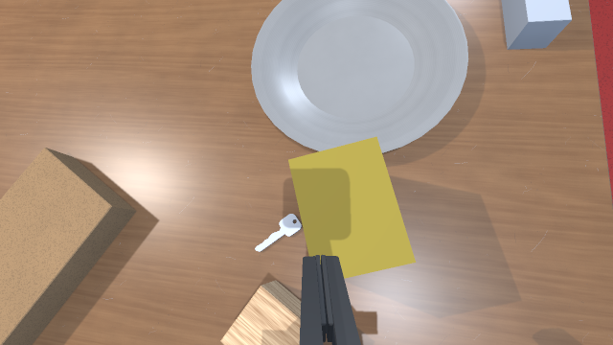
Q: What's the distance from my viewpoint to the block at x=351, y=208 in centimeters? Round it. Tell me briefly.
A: It's roughly 20 cm from the lens.
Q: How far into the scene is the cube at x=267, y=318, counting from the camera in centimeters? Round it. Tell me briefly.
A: About 24 cm from the camera.
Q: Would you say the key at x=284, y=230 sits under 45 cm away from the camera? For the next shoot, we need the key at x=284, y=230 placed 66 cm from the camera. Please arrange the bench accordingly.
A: Yes
